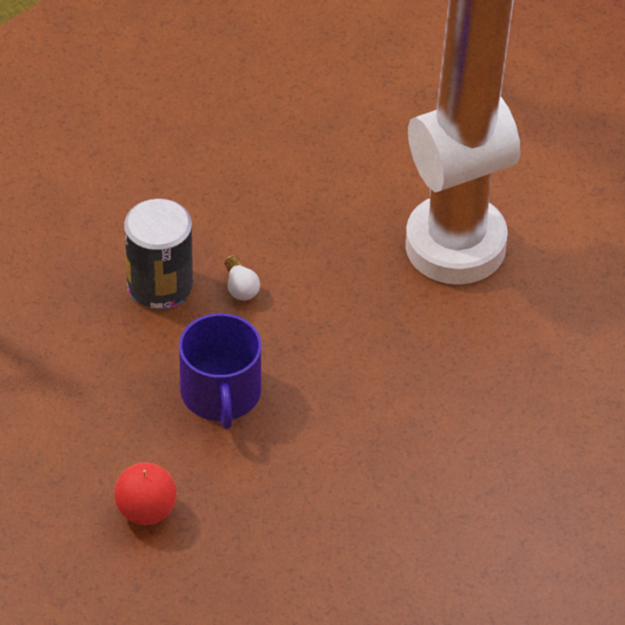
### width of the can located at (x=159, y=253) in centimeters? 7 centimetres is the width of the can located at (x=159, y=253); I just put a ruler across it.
7 centimetres

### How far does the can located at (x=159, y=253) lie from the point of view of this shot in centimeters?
335 centimetres

